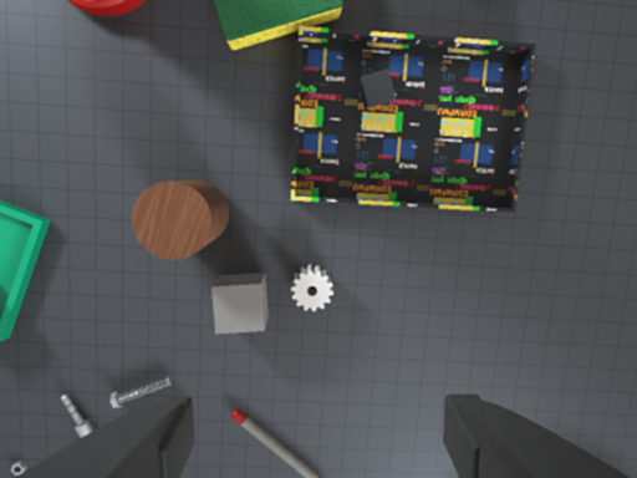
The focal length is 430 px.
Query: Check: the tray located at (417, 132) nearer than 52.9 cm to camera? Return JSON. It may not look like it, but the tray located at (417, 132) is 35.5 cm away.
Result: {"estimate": true}
